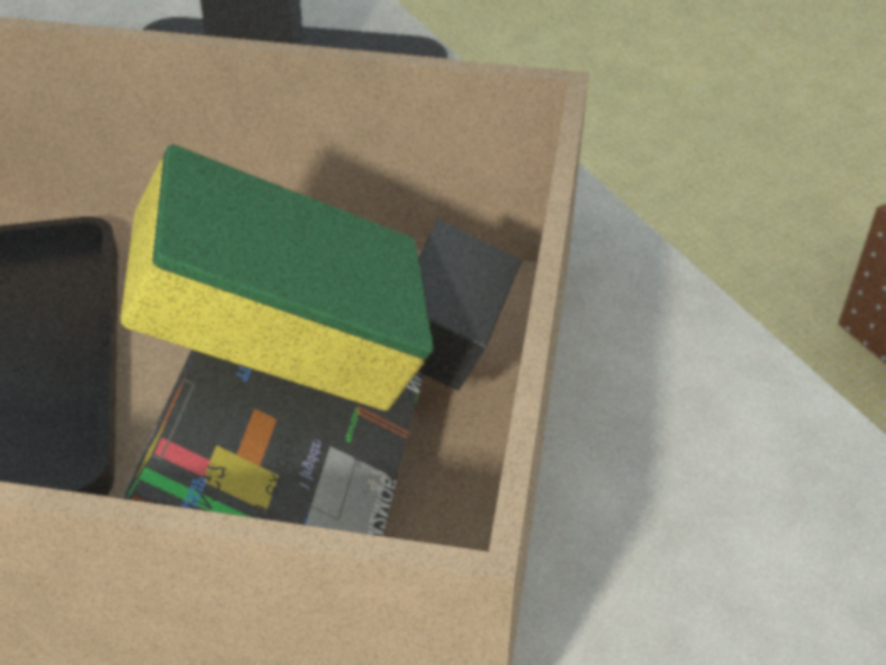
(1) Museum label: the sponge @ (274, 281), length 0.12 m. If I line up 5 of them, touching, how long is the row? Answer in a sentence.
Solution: It works out to 0.6 m.
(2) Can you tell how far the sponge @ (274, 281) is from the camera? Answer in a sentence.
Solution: Measured from the camera, the sponge @ (274, 281) is 0.423 m away.
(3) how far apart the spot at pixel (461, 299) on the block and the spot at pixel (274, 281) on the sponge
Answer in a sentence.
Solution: The Euclidean distance from the spot at pixel (461, 299) on the block to the spot at pixel (274, 281) on the sponge measures 0.107 m.
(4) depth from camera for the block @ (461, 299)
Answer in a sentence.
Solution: The block @ (461, 299) is at a depth of 0.505 m.
